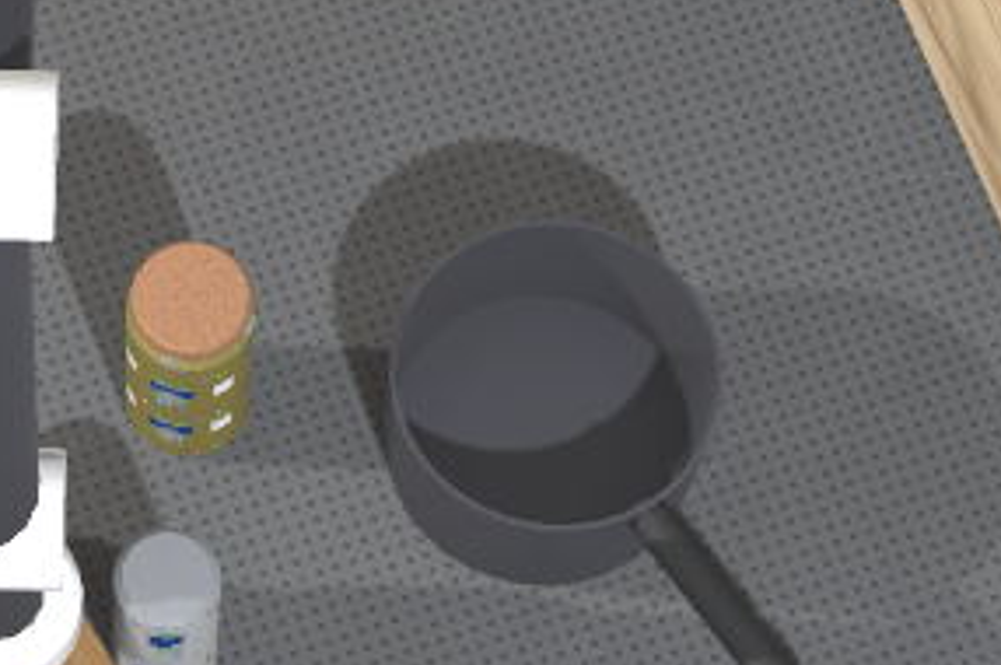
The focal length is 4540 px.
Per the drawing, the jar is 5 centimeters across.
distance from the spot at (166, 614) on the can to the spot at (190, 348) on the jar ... 11 centimeters
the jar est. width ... 5 centimeters
